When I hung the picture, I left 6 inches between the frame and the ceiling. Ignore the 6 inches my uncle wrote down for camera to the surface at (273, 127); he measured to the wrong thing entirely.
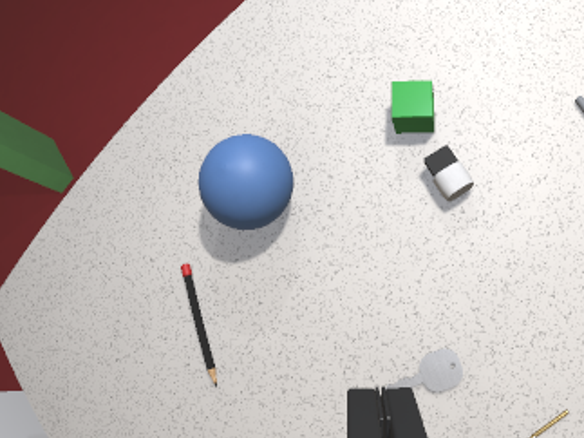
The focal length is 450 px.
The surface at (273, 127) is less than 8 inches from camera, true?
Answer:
no
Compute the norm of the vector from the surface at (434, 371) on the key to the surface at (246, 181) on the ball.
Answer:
7 inches
